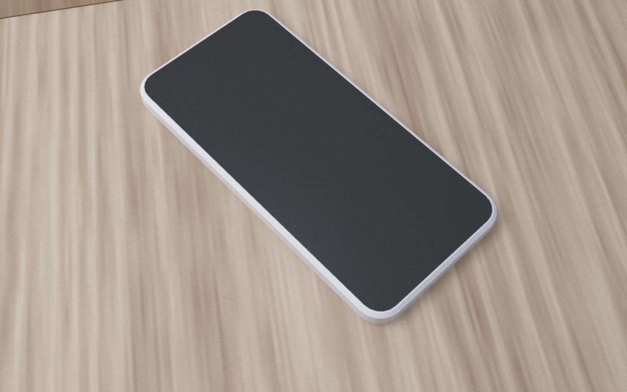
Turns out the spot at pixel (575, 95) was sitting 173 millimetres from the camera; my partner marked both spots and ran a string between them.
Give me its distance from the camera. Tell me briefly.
The stated value is 173 millimetres.
